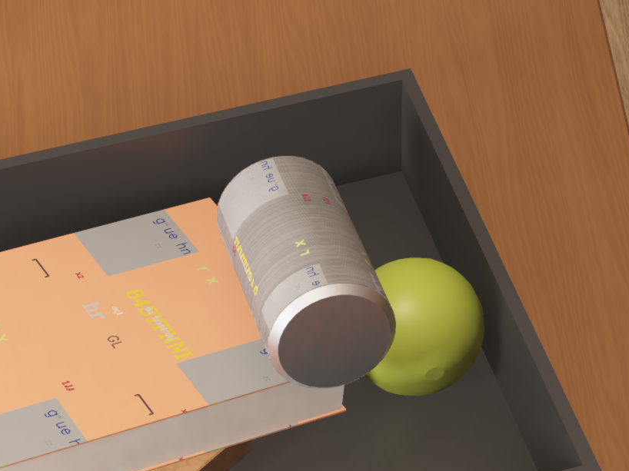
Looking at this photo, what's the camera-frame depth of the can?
136 cm.

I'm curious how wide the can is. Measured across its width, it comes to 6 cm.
6 cm.

